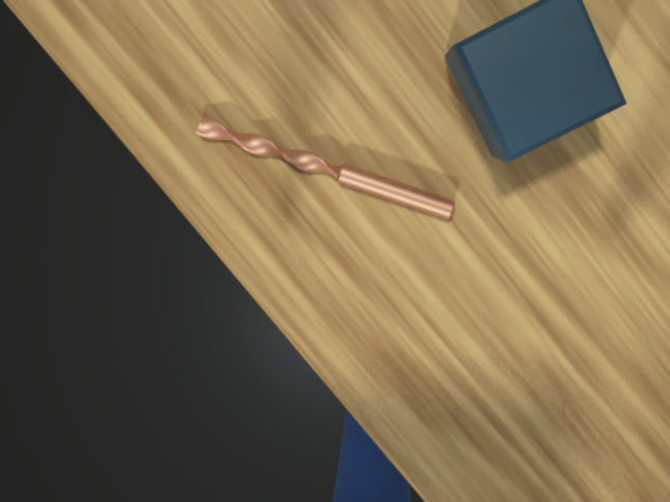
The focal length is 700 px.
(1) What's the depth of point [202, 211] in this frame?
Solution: about 20.1 centimetres
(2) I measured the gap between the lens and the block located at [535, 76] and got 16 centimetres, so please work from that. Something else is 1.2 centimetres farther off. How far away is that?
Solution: 17.2 centimetres
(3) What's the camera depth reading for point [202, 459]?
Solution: about 126 centimetres
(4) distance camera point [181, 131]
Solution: about 20 centimetres
